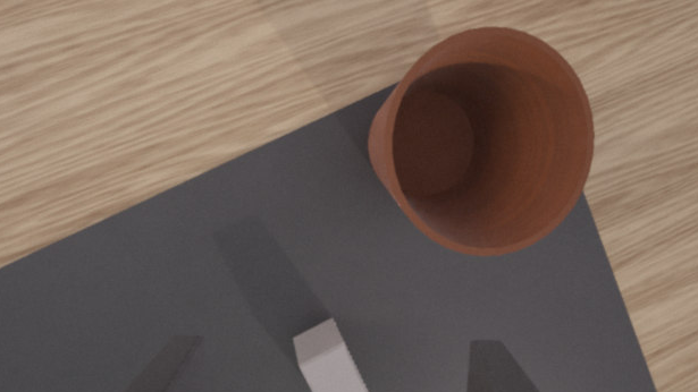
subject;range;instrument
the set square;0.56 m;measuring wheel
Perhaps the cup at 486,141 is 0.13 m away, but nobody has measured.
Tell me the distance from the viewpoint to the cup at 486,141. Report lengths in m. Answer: 0.242 m
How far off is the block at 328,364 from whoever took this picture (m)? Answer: 0.218 m
